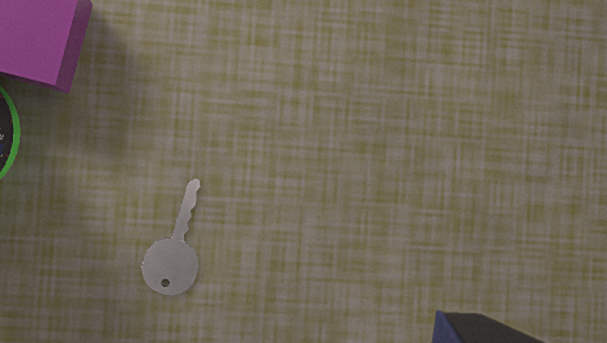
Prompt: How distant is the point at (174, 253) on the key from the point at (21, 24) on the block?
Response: Close to 0.127 meters.

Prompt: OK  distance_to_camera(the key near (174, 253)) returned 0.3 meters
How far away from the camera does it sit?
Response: 0.3 meters, going by the figure you gave.

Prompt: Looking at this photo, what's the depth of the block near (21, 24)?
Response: The camera is 0.24 meters from the block near (21, 24).

